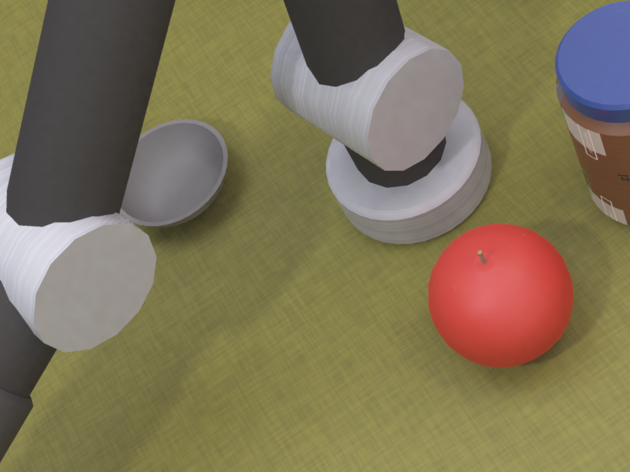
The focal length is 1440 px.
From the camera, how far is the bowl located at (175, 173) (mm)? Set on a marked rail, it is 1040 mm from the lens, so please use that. The stated value is 1040 mm.
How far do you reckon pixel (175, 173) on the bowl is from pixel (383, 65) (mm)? It comes to 258 mm.
